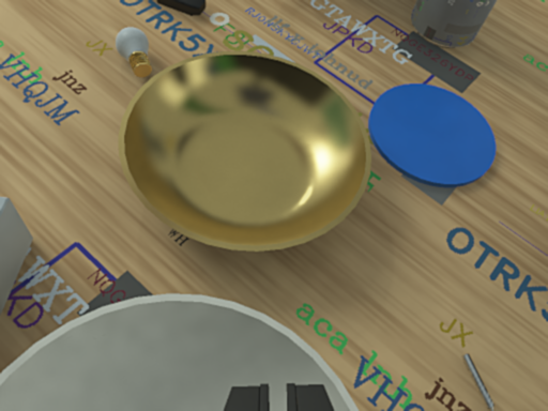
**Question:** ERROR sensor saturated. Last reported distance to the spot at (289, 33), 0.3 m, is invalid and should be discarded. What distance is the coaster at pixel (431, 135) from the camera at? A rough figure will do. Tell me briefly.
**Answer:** The depth at the coaster at pixel (431, 135) is 0.32 m.

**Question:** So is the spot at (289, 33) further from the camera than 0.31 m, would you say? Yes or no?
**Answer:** Yes

